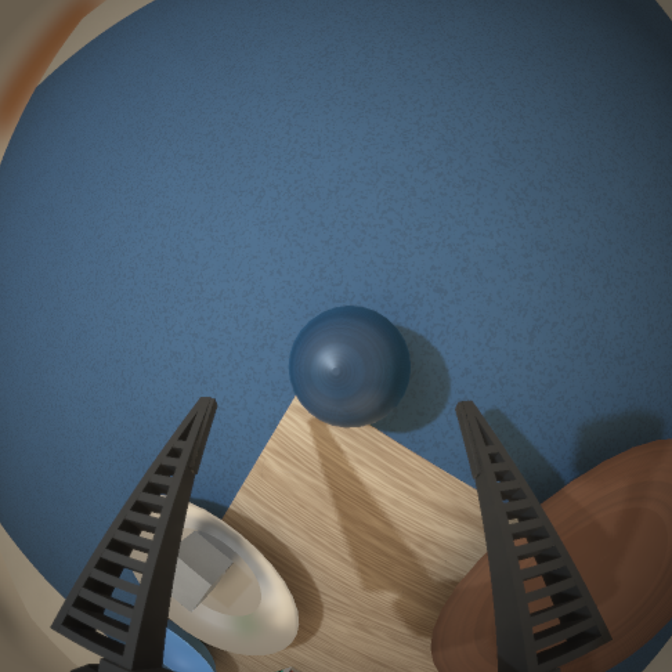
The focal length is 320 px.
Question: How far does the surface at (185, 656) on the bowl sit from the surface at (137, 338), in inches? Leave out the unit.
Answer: 14

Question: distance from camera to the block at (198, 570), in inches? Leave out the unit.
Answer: 6.5

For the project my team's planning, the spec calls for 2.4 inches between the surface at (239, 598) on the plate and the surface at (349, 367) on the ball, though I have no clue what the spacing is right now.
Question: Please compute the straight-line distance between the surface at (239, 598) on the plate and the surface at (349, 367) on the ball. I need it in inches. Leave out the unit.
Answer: 8.7

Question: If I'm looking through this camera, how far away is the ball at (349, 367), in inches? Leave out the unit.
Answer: 4.8

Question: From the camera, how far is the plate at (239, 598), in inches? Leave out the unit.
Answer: 7.4

